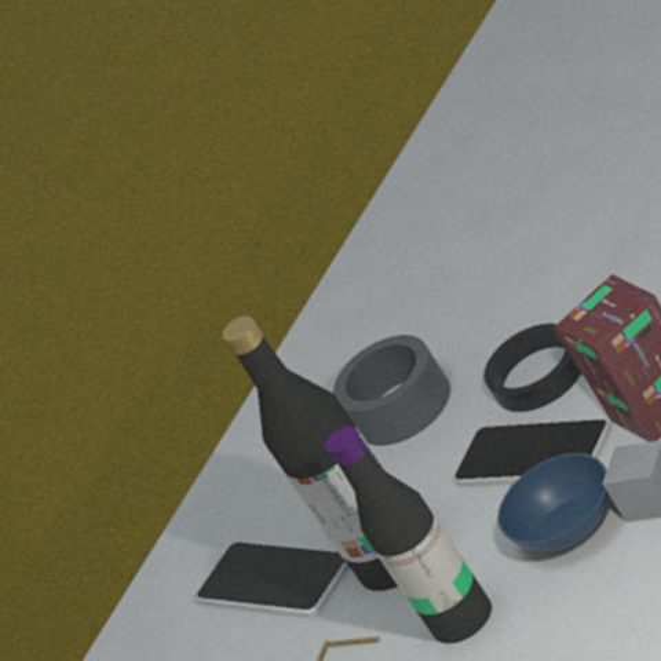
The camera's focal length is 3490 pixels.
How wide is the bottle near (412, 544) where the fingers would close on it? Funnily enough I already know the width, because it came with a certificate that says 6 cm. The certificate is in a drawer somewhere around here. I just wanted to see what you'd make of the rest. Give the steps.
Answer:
Real span ~ 6.0 cm (given)
There's nothing to calculate: the width is 6.0 cm.
